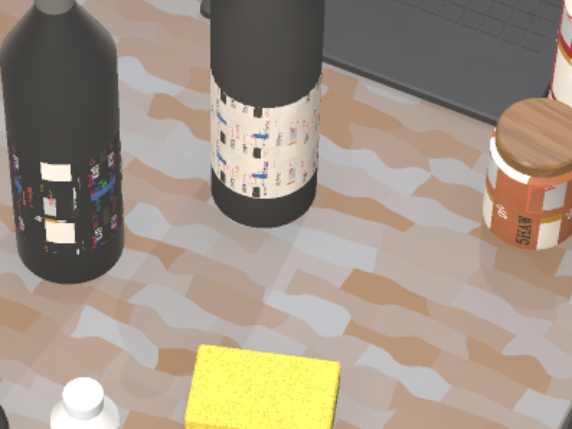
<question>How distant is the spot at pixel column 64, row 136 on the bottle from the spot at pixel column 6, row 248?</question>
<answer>Roughly 0.2 m in a straight line.</answer>
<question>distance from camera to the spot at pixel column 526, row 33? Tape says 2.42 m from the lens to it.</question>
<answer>2.42 m from the camera.</answer>
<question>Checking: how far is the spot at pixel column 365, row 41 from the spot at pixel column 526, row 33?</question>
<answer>I get 0.14 m.</answer>
